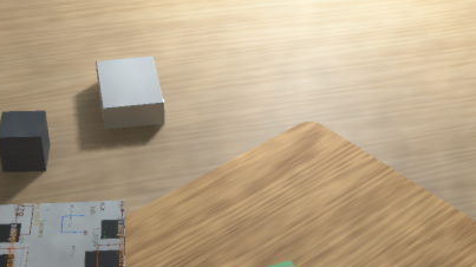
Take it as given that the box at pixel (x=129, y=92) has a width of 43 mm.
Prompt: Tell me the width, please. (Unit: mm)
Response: 43 mm

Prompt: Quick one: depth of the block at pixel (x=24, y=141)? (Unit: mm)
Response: 552 mm

